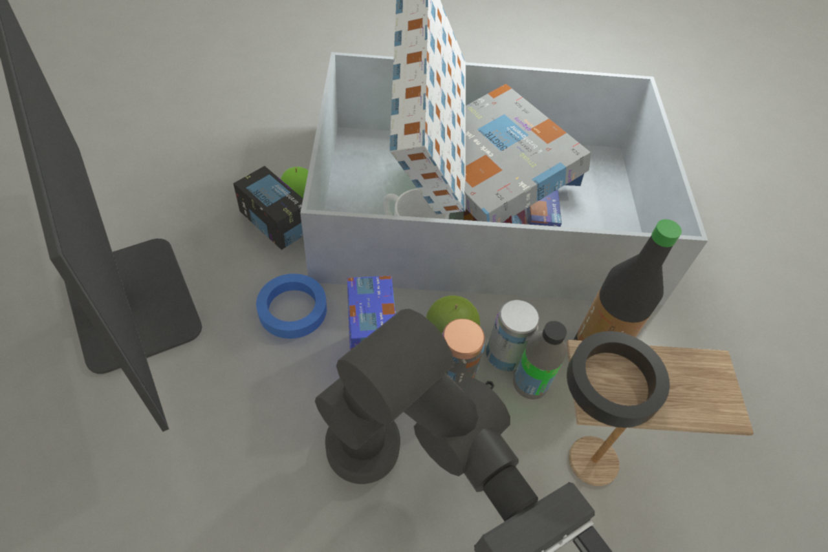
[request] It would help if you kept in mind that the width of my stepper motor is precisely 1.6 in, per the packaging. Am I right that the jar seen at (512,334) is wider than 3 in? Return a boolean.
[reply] false
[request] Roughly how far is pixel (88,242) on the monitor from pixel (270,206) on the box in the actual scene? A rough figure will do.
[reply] 14 in
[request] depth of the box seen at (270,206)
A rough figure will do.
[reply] 40 in
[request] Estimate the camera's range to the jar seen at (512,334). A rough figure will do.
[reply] 34 in
